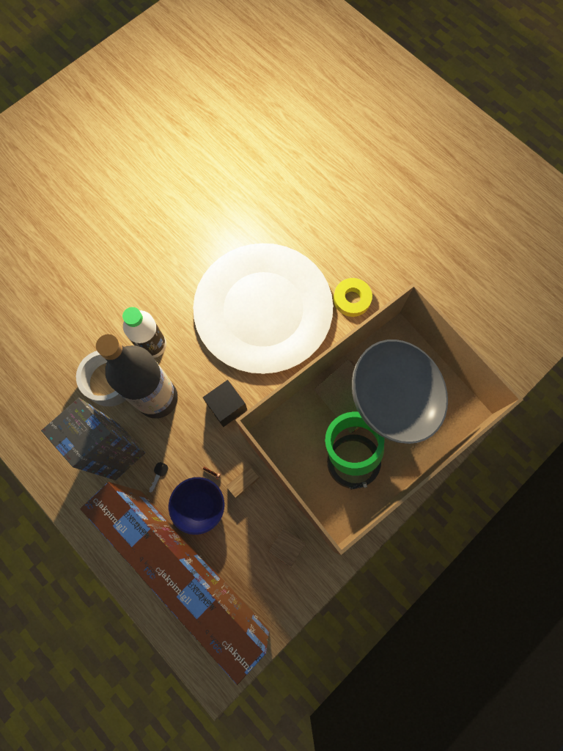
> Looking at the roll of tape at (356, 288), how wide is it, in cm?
7.1
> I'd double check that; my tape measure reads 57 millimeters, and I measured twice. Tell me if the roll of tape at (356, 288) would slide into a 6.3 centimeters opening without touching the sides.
yes
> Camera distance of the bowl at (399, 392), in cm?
74.2
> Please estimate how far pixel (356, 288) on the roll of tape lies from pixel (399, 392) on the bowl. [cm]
18.9
